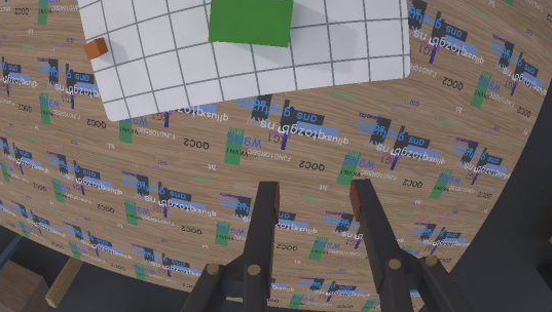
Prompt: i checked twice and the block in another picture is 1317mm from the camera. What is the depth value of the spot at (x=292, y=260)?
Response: Its depth is about 553mm.

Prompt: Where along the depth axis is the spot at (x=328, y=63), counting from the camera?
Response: That's 380mm.

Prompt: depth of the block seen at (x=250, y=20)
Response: Approximately 312mm.

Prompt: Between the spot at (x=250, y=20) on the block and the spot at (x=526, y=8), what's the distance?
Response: Looks like 439mm.

